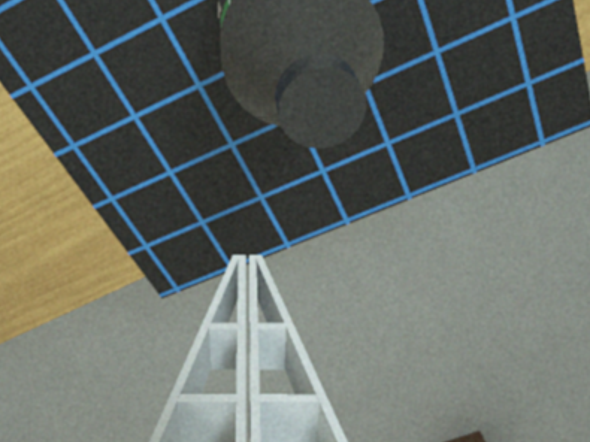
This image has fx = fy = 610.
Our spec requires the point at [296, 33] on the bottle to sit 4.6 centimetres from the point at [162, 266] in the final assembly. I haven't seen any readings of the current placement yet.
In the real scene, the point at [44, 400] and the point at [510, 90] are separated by 134.7 centimetres, point to point.
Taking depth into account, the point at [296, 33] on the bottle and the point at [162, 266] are 28.2 centimetres apart.
